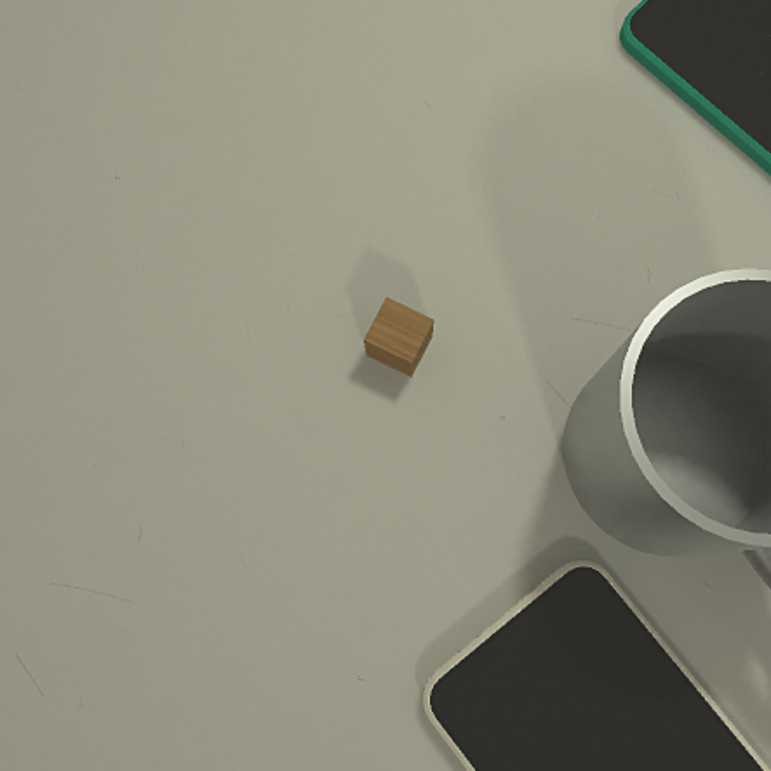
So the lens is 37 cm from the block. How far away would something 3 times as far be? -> 111 cm.
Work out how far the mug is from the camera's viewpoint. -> About 38.2 cm.
